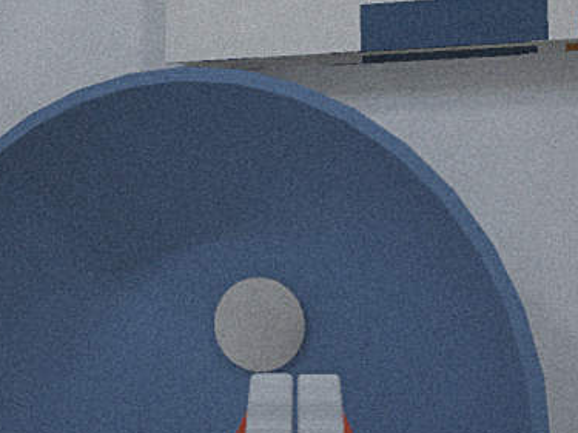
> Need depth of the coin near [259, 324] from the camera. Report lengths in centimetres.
I'd say 13.2 cm.
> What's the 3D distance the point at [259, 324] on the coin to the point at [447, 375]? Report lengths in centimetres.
My estimate is 4.7 cm.
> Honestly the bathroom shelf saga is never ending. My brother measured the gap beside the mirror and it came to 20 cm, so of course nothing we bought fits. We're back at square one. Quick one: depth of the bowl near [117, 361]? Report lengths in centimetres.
Roughly 14.1 cm from the viewpoint.
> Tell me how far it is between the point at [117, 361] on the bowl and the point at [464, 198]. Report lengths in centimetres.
It's about 10.2 cm.
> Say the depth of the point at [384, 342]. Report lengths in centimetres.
12.5 cm.
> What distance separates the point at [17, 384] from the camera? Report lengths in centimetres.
I'd estimate 13.6 cm.
